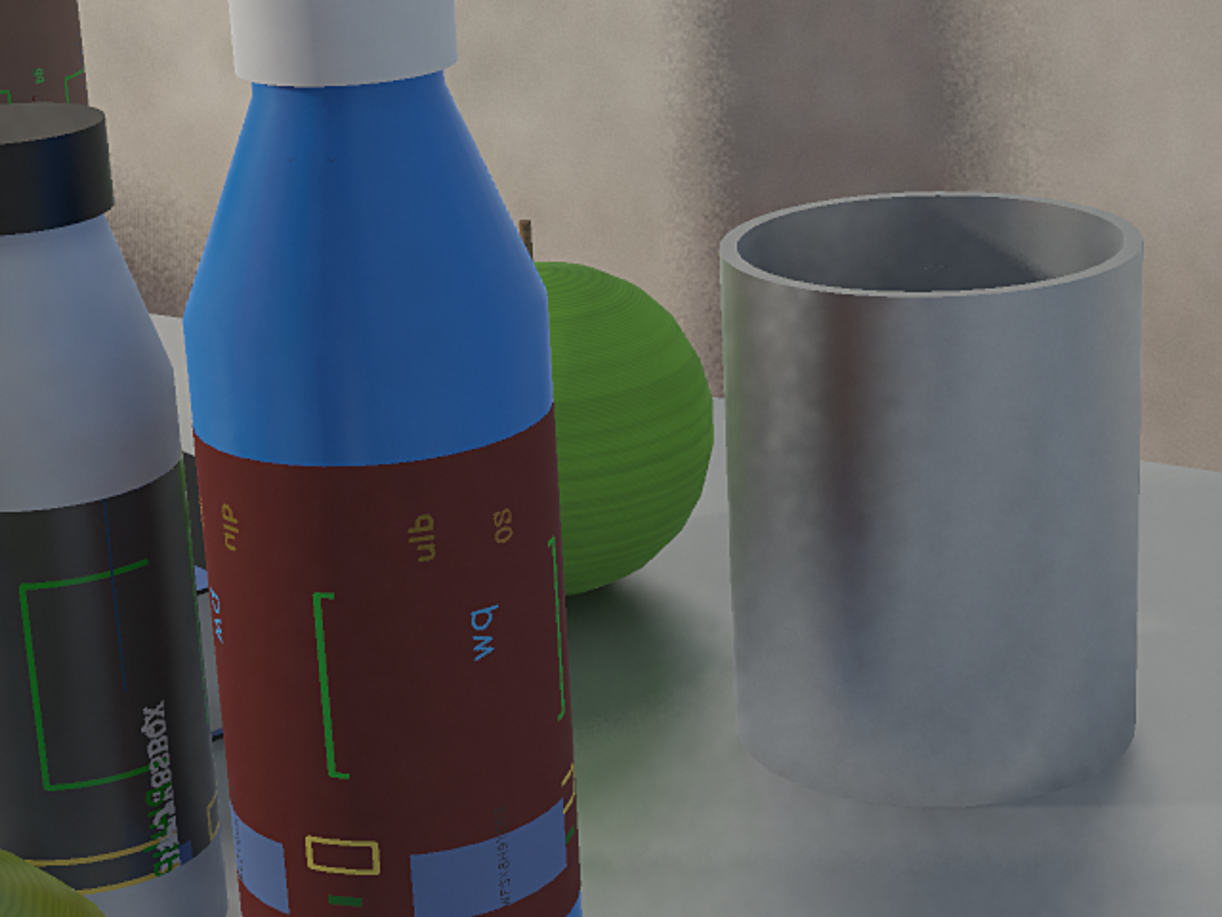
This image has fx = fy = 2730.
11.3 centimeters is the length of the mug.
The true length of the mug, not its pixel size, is 11.3 centimeters.
